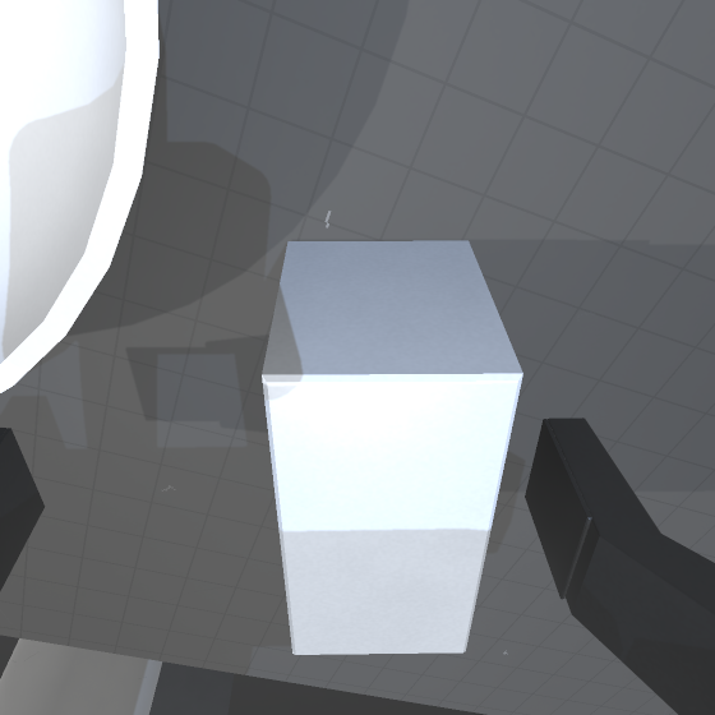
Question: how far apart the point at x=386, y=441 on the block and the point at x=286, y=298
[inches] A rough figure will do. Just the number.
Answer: 1

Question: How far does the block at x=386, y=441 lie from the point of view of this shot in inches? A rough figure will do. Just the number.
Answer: 3

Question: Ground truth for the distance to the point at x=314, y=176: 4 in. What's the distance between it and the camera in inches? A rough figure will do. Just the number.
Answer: 4

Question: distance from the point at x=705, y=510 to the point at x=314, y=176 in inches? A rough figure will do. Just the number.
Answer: 5

